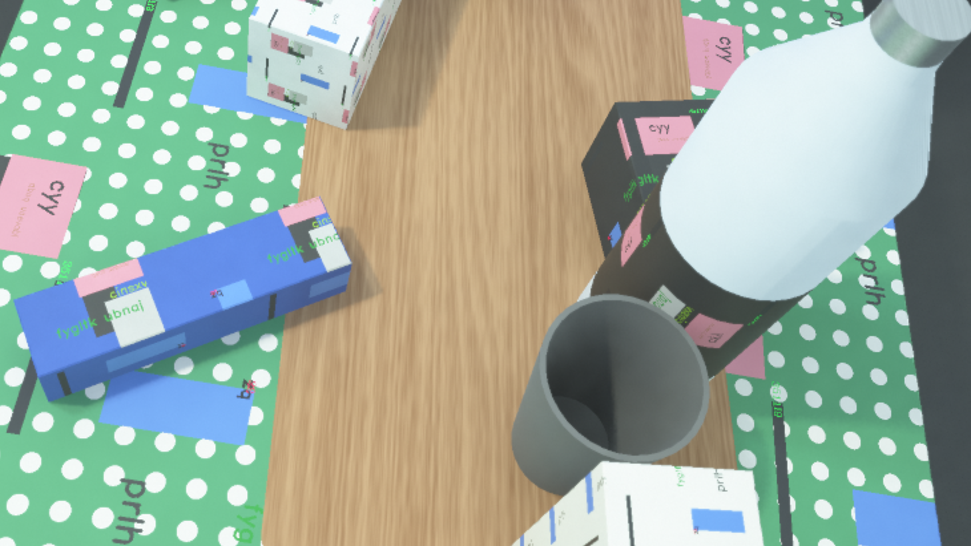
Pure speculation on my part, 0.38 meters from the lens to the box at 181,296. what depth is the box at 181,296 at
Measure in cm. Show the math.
Physical size ≈ 17.4 cm
Edge pixels: (29, 351), (338, 236)
Size in the image = √((338 - 29)² + (351 - 236)²) = 330 px
Focal length ≈ 1060 px
Distance = focal length · physical size / size in the image = 1060 · 17.4 / 330 = 55.9 cm
